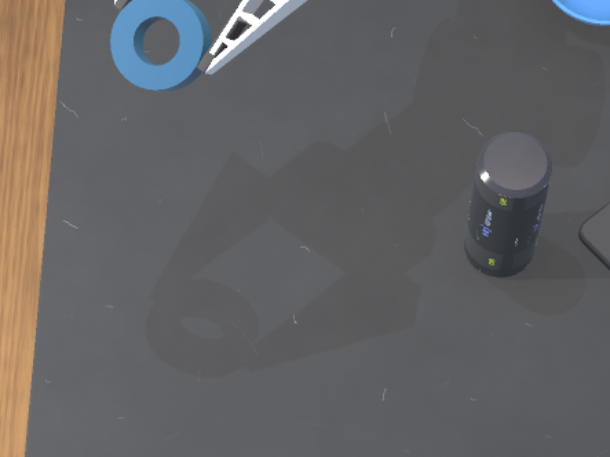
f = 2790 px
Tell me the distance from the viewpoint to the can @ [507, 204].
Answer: The camera is 6.5 feet from the can @ [507, 204].
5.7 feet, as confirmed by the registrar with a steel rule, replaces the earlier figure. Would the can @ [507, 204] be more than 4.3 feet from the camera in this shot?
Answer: yes
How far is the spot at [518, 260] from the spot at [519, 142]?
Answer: It comes to 0.3 feet.
